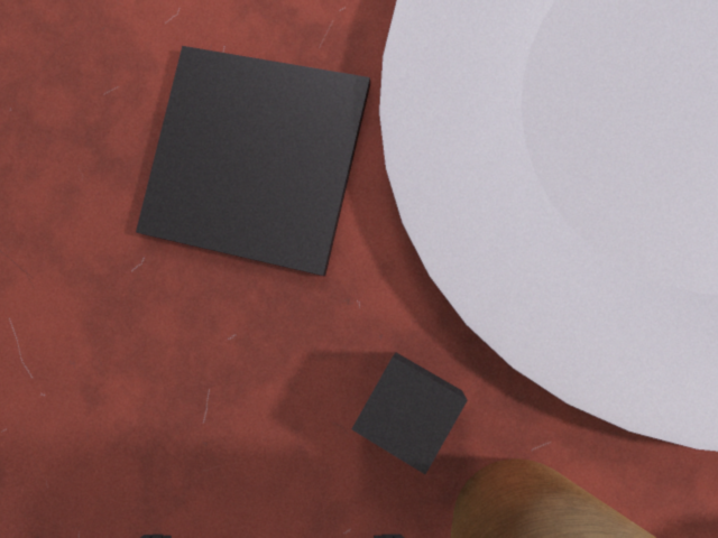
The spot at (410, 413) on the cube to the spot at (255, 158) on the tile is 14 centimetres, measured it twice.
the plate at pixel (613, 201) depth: 28 centimetres
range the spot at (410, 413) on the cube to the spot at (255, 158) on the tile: 14 centimetres
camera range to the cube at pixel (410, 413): 25 centimetres
